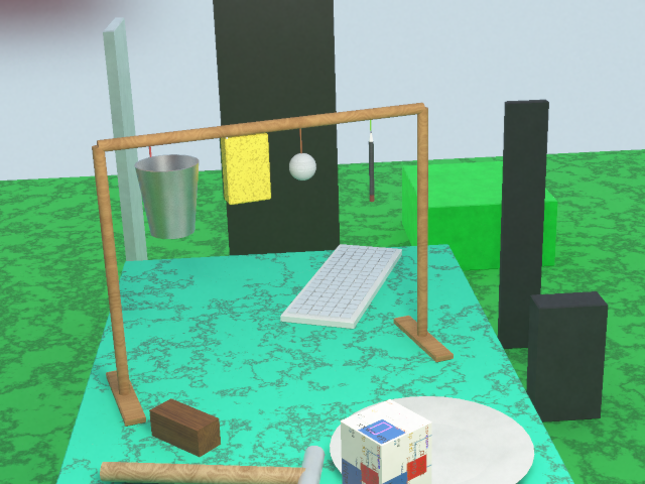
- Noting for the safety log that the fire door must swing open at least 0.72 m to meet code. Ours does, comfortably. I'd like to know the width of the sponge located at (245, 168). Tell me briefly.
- The sponge located at (245, 168): about 0.07 m.
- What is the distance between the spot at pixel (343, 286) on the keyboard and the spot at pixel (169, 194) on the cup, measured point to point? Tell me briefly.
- Looks like 0.57 m.
